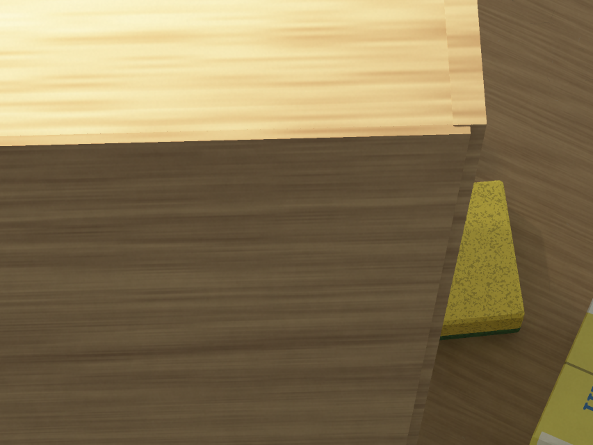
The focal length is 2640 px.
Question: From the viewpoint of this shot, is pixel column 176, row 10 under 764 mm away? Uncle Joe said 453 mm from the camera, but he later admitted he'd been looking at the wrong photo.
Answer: No.

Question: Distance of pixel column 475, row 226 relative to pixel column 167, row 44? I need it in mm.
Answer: 593

